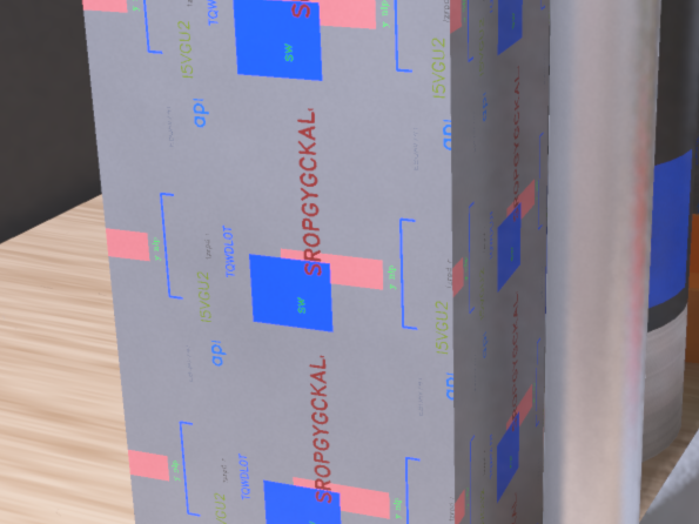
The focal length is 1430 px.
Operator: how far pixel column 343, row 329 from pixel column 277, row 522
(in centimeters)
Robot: 5 centimeters
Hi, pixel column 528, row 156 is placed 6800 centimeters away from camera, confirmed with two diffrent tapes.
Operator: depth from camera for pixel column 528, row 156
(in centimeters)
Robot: 6800 centimeters can't be right. It looks like about 31.2 centimeters.
